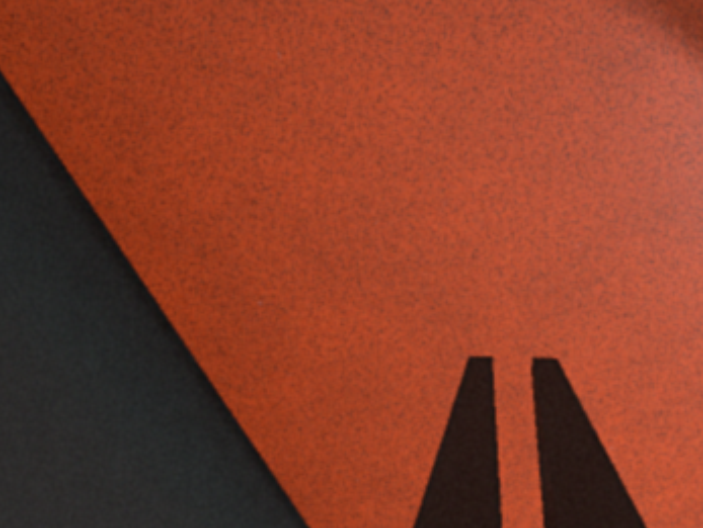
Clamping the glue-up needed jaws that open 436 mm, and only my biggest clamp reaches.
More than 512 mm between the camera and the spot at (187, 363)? Yes.
